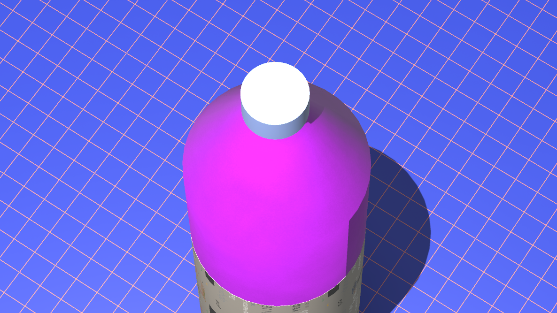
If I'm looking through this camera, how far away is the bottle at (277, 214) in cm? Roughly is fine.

96 cm

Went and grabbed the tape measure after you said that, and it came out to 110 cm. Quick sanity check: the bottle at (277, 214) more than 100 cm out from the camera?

Yes

